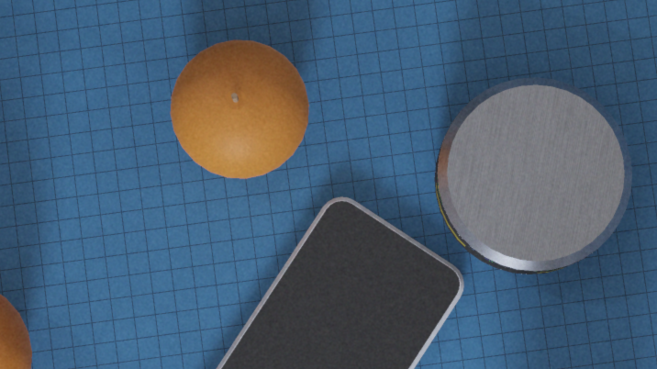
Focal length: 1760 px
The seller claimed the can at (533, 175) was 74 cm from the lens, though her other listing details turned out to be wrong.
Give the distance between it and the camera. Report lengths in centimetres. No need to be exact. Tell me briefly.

76 cm or so.

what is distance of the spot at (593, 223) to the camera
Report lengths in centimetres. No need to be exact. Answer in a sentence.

The camera is 76 cm from the spot at (593, 223).

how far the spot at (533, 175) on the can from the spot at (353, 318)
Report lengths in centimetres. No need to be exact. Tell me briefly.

Roughly 10 cm.

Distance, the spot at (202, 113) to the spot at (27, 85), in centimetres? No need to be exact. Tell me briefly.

10 cm

